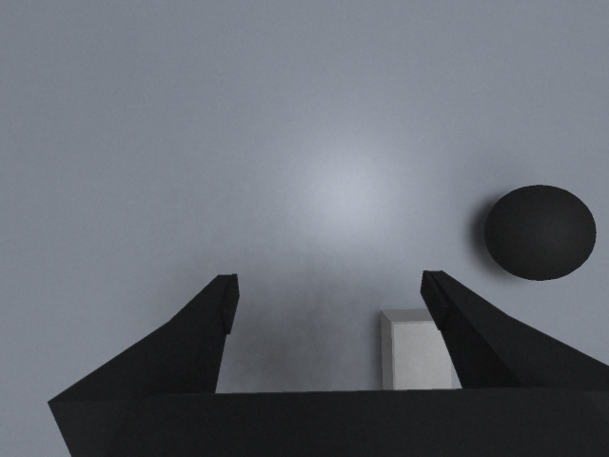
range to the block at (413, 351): 26.1 centimeters
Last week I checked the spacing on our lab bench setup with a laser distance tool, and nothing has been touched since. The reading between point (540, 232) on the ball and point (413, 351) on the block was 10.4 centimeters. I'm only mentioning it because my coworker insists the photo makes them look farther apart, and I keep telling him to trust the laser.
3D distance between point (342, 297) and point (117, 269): 16.7 centimeters
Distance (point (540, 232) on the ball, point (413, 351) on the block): 10.4 centimeters
